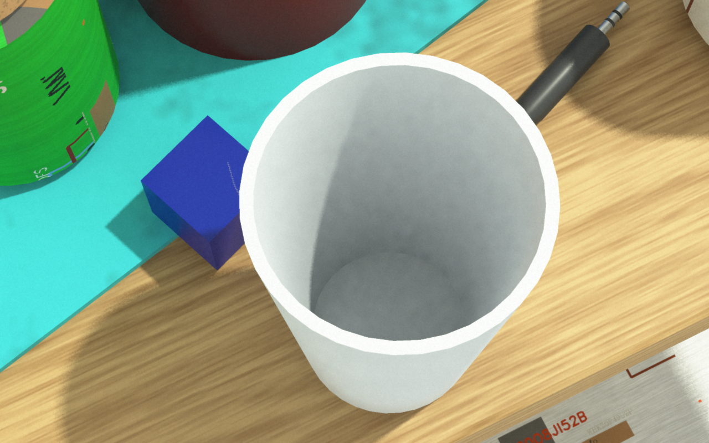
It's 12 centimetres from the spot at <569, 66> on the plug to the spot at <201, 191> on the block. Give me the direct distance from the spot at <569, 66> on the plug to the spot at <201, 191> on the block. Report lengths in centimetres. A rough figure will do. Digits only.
12
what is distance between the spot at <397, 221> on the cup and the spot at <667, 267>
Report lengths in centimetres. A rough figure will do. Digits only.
9
